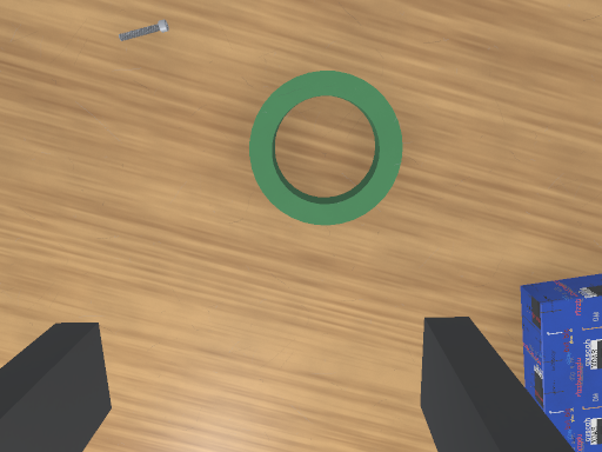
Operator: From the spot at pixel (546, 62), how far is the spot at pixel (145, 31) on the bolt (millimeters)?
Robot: 284 mm.
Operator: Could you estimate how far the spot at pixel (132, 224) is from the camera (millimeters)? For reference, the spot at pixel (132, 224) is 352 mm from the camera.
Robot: 352 mm.
